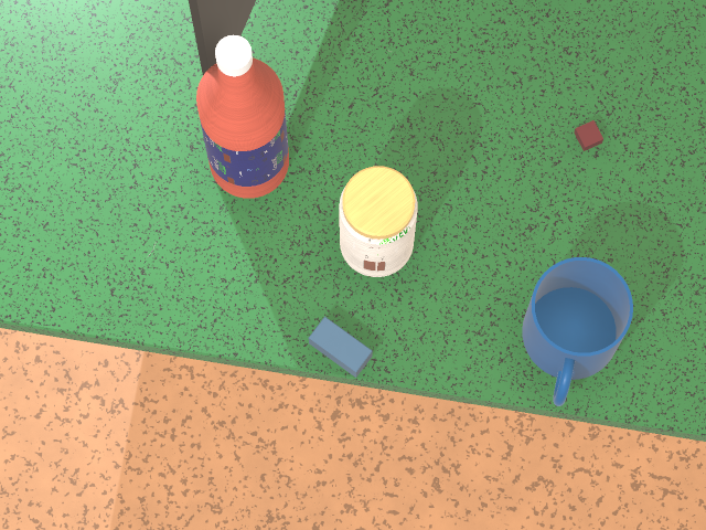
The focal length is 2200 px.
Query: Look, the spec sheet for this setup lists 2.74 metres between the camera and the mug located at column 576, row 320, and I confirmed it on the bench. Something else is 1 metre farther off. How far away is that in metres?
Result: 3.74 metres
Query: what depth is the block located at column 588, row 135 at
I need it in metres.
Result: 2.79 metres
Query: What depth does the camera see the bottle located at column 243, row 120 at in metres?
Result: 2.52 metres
